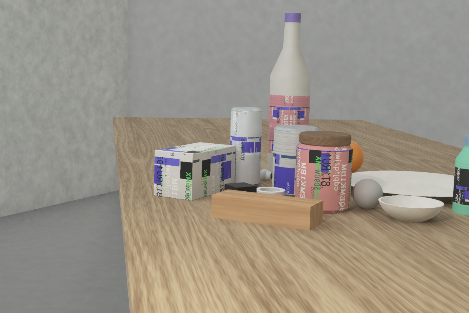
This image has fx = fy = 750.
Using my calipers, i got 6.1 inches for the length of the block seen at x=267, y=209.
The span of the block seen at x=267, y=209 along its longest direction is 6.1 inches.
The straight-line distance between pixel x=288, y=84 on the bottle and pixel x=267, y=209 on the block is 17.2 inches.
